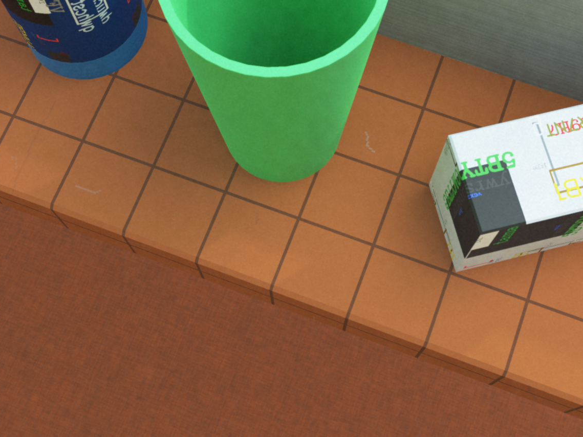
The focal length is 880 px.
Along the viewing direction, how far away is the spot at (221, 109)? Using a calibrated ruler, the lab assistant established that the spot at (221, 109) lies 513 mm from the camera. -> 513 mm.
